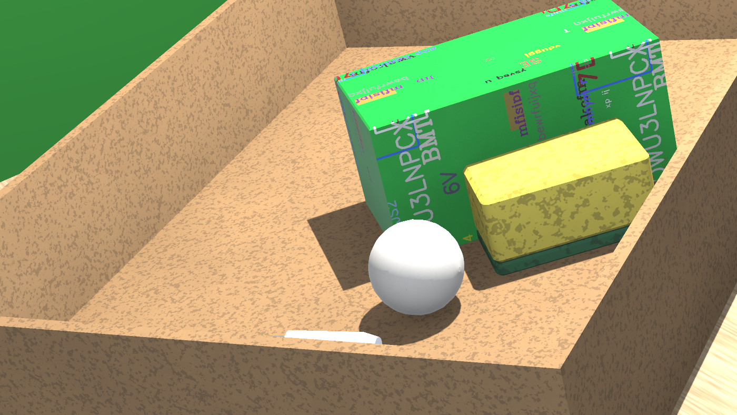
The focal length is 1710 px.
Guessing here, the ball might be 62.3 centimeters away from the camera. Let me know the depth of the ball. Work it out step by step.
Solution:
Real size: about 3.9 cm
Edge pixels: (373, 288), (458, 246)
Size in pixels = sqrt((458 - 373)^2 + (288 - 246)^2) = 95 px
Distance from the camera = focal length * real size / size in pixels = 1710 * 3.9 / 95 = 70.2 cm
